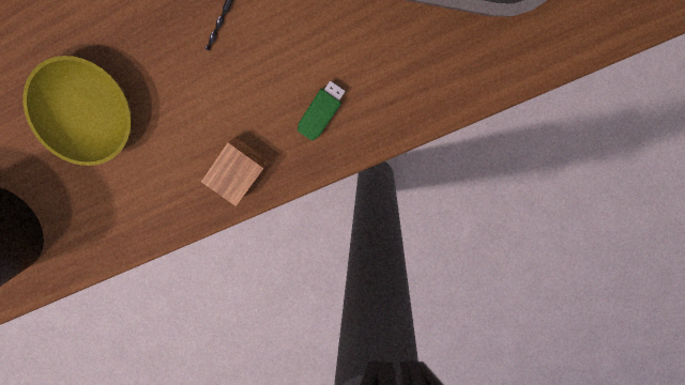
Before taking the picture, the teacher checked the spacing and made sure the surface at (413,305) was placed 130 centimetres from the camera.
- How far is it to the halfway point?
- 65 centimetres
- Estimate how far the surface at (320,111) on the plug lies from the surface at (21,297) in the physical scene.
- ~36.4 centimetres
